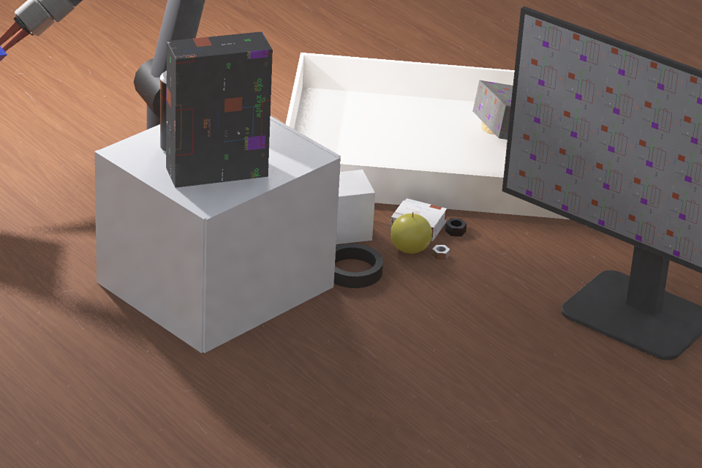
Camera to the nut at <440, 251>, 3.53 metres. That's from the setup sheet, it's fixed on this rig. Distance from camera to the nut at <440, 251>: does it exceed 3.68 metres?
No

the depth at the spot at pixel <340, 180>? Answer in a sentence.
Relative to the camera, the spot at pixel <340, 180> sits at a depth of 3.55 metres.

